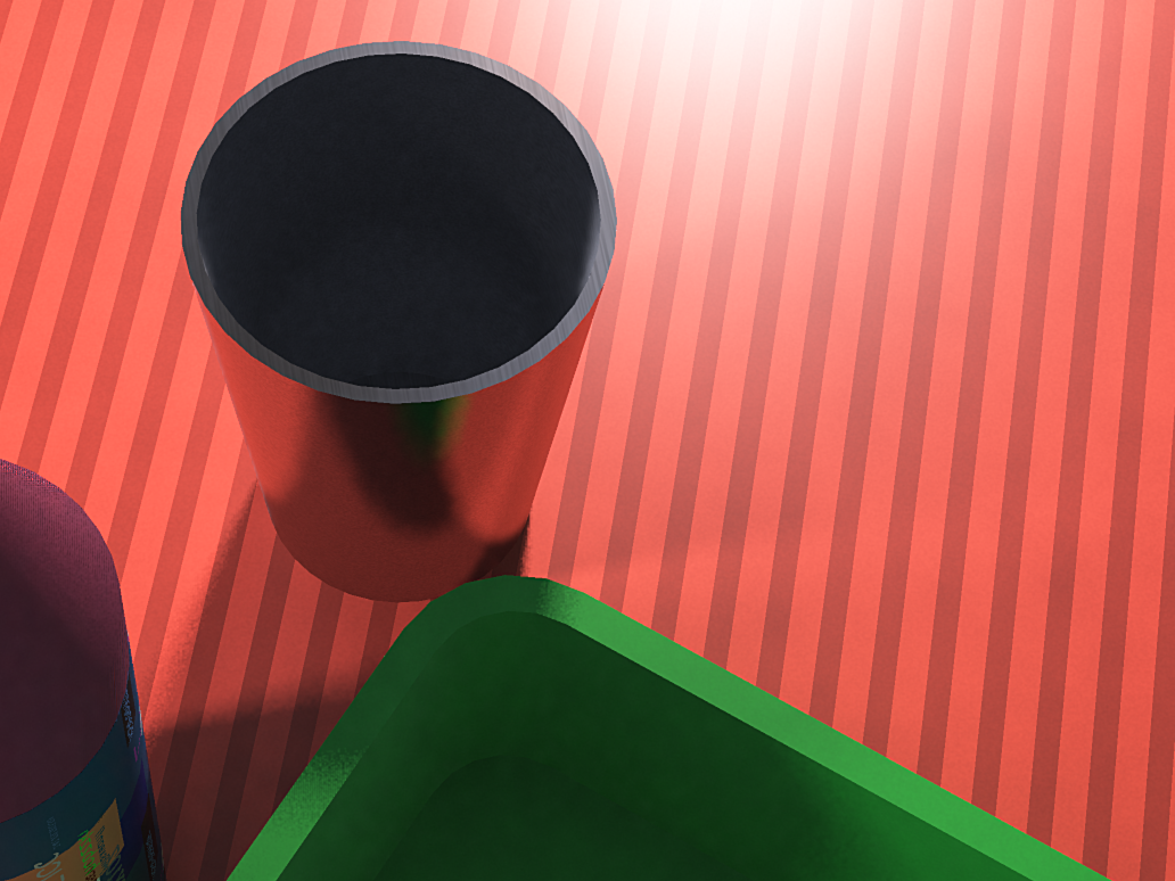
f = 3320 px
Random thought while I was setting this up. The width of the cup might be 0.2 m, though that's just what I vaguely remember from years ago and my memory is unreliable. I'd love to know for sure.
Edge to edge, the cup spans 0.077 m.
